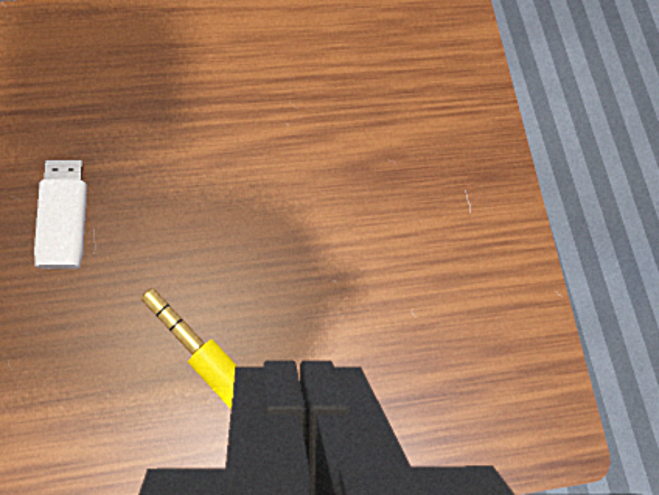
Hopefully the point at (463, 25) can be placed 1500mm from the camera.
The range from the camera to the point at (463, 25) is 274mm.
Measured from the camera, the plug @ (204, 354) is 206mm away.
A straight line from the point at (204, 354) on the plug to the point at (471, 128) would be 152mm long.
